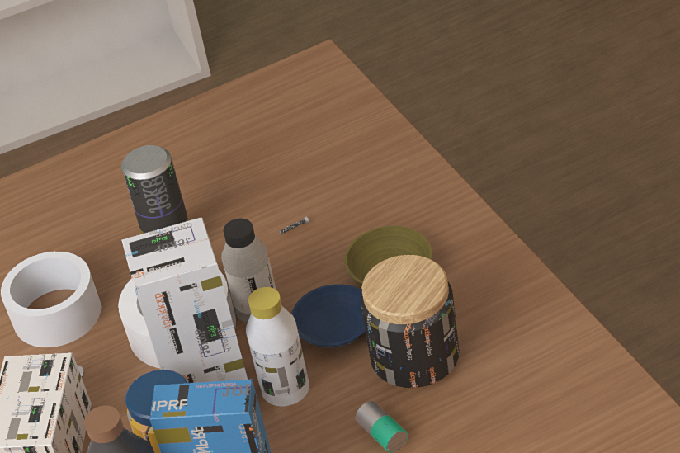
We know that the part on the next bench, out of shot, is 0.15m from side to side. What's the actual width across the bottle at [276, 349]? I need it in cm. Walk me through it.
Distance ~ 150.2 cm
Endpoints: (251, 352), (299, 340)
Span in the image = sqrt((299 - 251)**2 + (352 - 340)**2) = 49 px
Focal length ~ 1570 px
Actual span = distance * span in the image / focal length = 150.2 * 49 / 1570 = 4.7 cm
